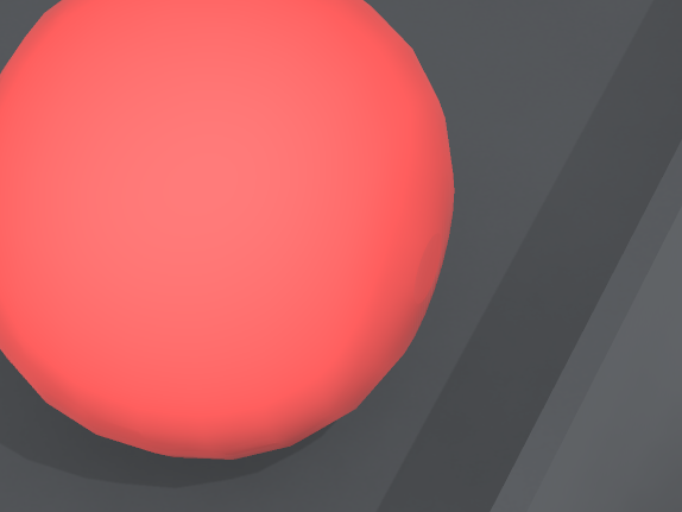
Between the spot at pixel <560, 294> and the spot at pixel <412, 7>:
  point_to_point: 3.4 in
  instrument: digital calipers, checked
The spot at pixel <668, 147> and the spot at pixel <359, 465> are 4.1 in apart.
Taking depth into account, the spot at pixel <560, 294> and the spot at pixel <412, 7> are 3.4 in apart.
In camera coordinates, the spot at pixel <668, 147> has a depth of 29.7 in.
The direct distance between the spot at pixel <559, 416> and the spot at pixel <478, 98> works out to 7.5 in.
